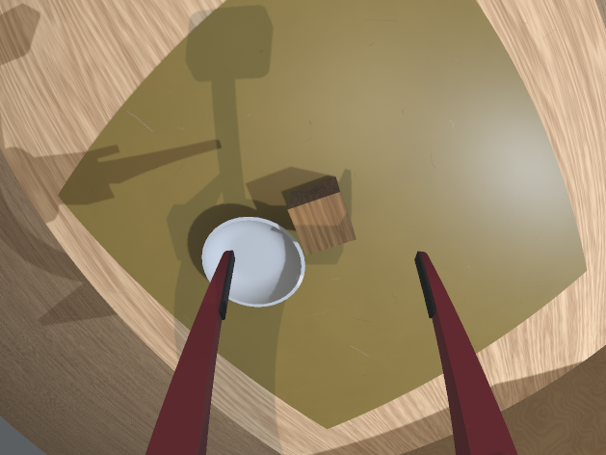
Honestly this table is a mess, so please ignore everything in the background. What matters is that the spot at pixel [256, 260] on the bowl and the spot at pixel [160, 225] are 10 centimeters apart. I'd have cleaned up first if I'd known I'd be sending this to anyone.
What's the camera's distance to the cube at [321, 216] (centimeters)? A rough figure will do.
25 centimeters

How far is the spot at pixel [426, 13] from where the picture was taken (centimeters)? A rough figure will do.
22 centimeters

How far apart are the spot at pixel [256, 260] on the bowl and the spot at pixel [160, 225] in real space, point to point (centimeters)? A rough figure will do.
10 centimeters

